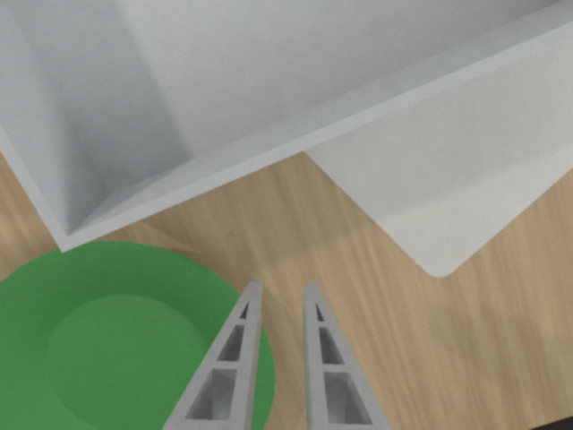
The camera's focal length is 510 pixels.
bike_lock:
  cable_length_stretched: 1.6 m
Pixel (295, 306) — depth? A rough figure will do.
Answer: 0.26 m
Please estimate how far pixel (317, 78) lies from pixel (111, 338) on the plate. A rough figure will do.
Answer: 0.16 m
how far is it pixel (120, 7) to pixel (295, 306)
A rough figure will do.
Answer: 0.16 m
